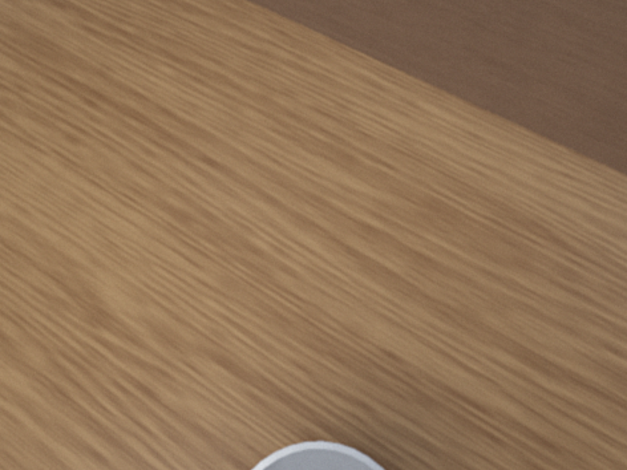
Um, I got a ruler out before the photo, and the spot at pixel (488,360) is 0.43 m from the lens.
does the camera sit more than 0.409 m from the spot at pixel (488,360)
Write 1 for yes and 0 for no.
1

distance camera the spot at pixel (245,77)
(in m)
0.566

